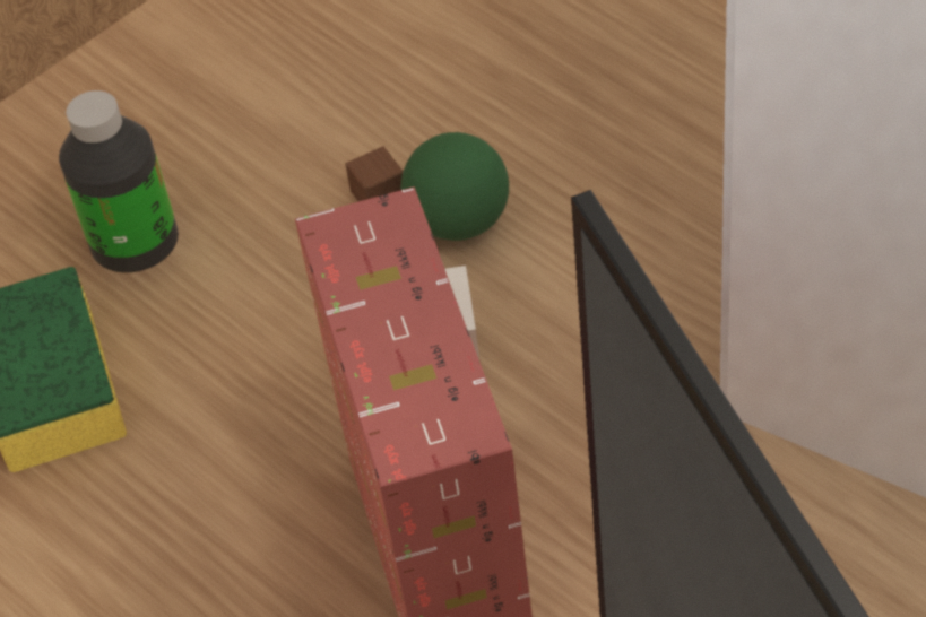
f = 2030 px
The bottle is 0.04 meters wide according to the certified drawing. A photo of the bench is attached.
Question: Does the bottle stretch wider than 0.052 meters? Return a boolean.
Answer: False

